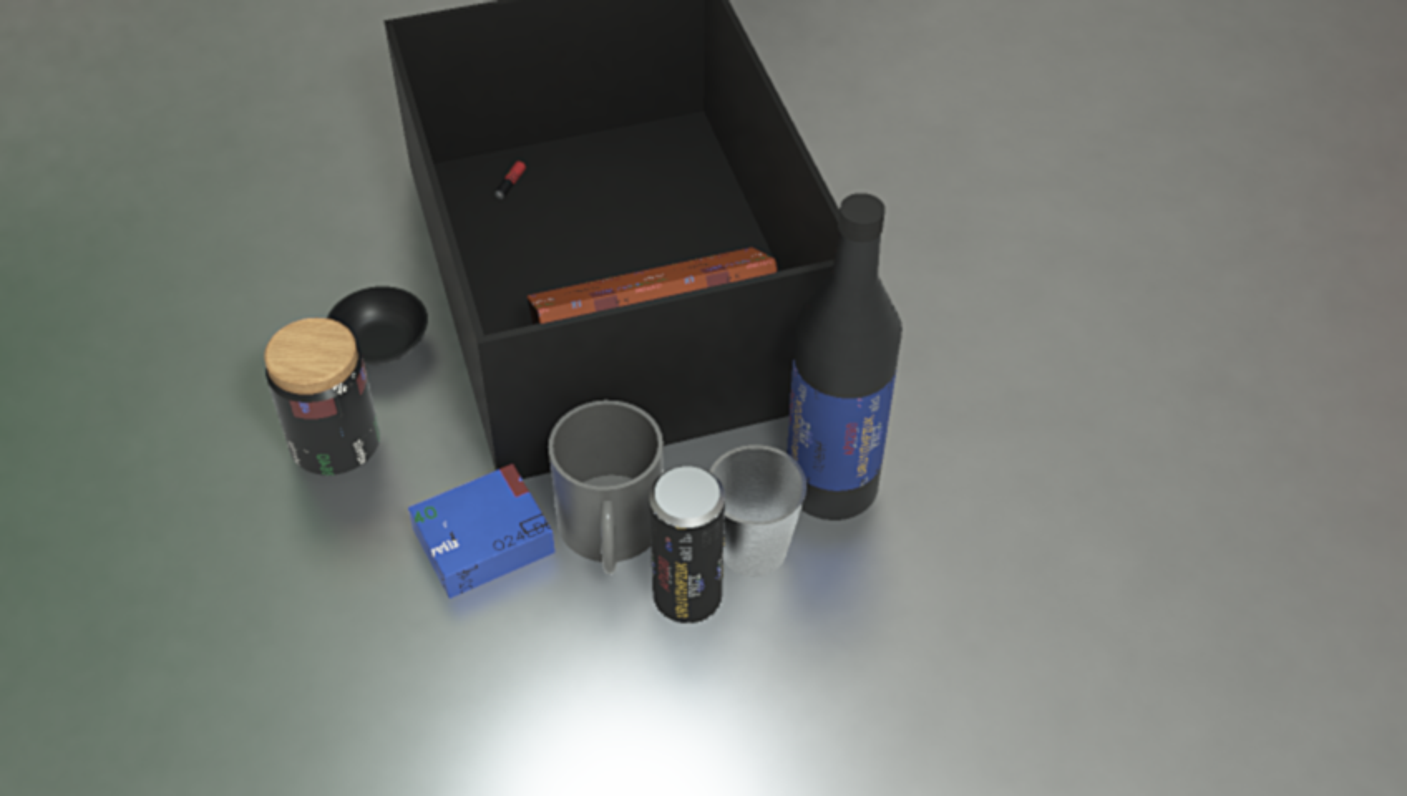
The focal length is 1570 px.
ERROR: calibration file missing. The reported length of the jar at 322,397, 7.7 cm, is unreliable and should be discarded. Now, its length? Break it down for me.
Distance from the camera ~ 123.5 cm
Edges: (302, 320), (340, 472)
Apparent span = sqrt((340 - 302)**2 + (472 - 320)**2) = 157 px
Physical span = distance from the camera * apparent span / focal length = 123.5 * 157 / 1570 = 12.3 cm
